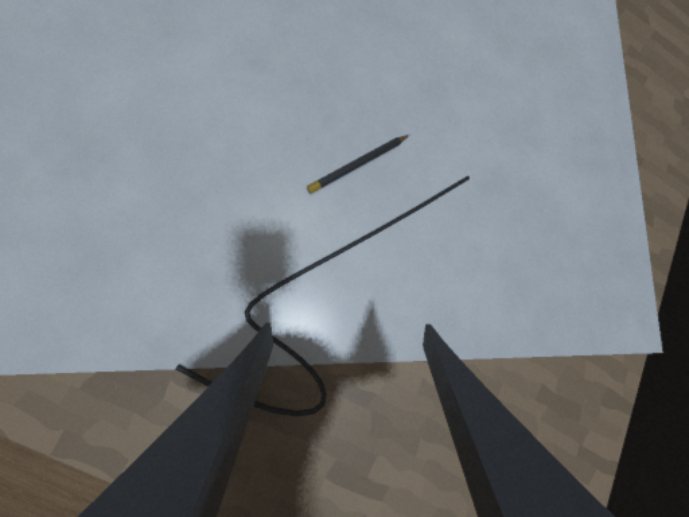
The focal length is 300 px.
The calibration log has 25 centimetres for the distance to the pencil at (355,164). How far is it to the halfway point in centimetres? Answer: 12.5
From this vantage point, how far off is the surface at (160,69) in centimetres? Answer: 23.7
